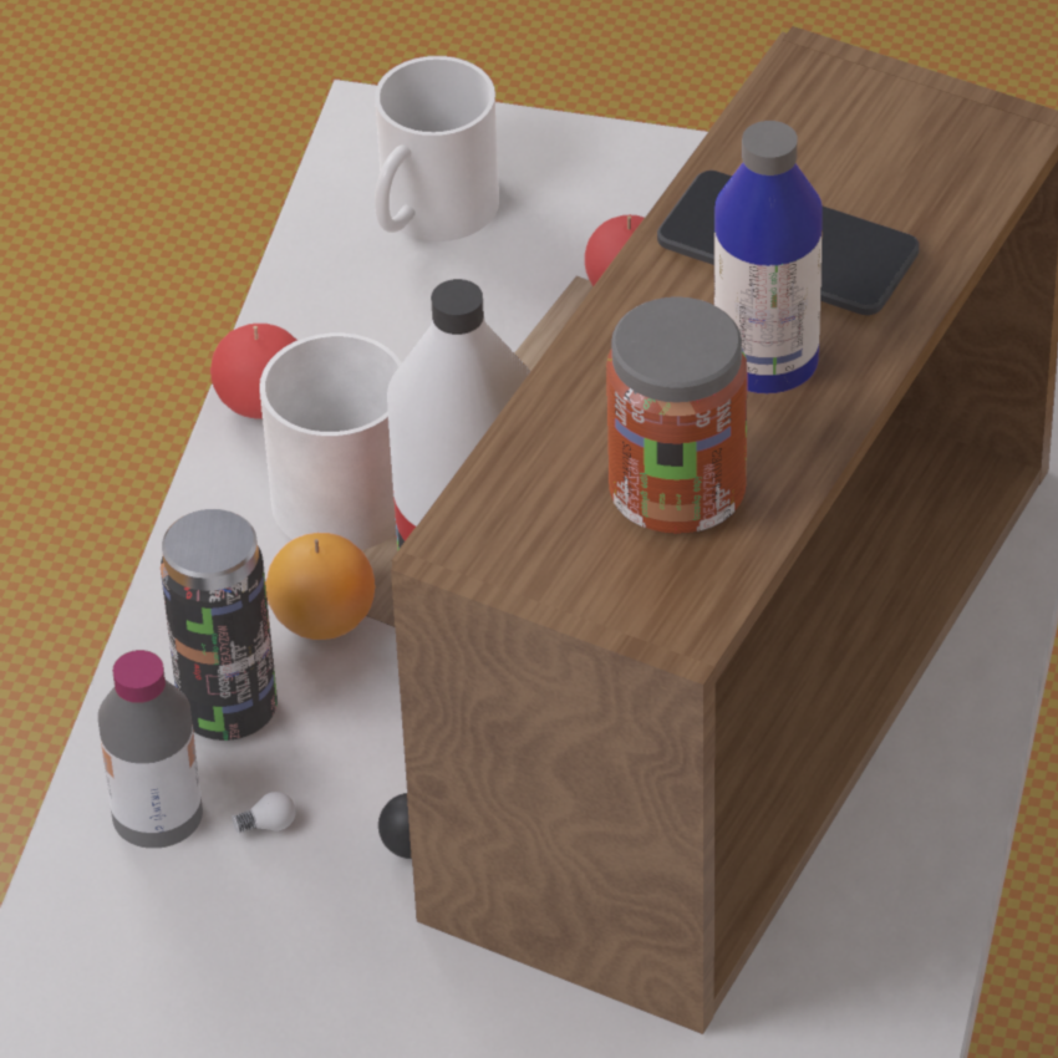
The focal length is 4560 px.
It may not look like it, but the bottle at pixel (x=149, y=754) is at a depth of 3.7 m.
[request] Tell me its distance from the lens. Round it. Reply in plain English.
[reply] The camera sees the bottle at pixel (x=149, y=754) at a depth of 3.7 m.
